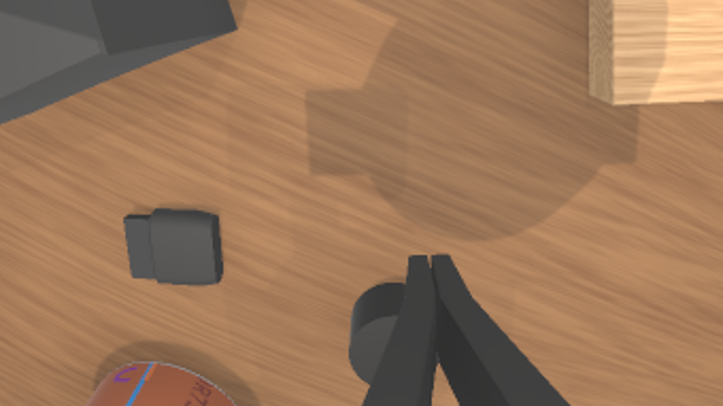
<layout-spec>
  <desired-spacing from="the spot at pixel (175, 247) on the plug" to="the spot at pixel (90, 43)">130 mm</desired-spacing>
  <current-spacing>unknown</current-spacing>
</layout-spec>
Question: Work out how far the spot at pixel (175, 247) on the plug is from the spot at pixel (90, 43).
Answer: about 108 mm

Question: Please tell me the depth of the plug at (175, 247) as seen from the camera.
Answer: about 182 mm

